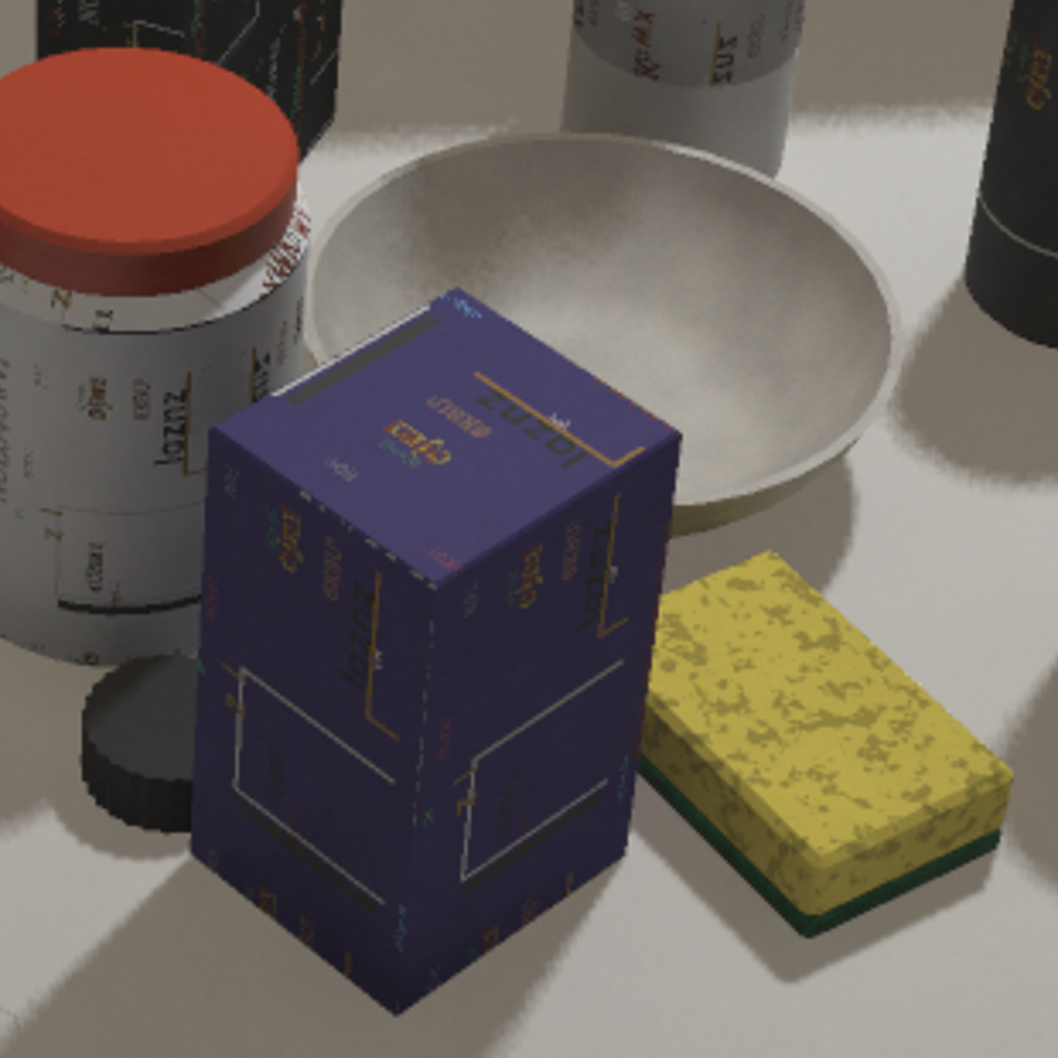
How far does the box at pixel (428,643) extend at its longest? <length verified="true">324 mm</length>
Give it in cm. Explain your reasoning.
Actual size = 32.4 cm (from the question)
So the length is 32.4 cm.
